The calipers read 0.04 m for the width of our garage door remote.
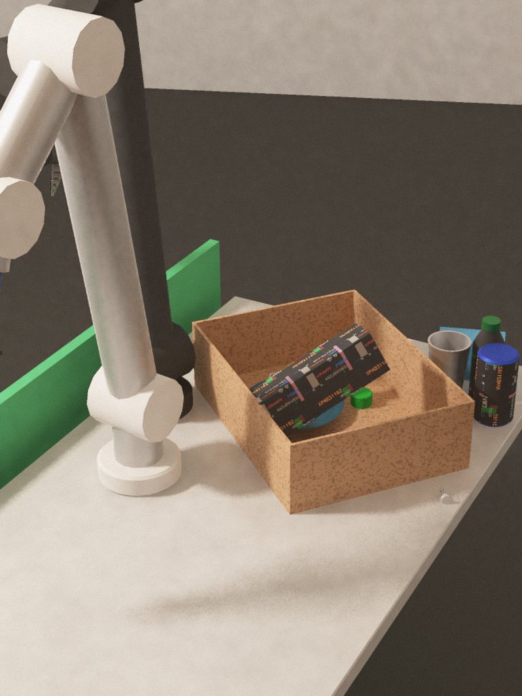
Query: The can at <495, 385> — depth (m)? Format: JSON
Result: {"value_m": 2.04}
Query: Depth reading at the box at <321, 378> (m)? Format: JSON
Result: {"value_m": 1.94}
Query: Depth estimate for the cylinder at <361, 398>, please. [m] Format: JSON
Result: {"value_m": 2.12}
